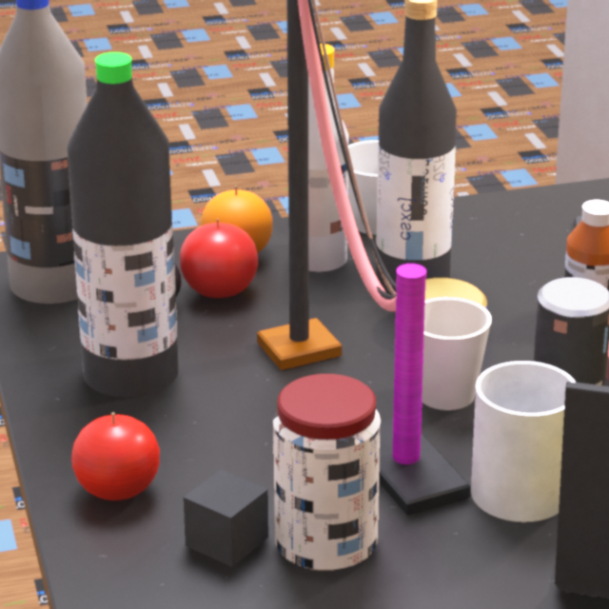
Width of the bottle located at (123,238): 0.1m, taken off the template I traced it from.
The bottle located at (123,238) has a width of 0.1m.
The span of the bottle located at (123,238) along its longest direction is 0.37m.
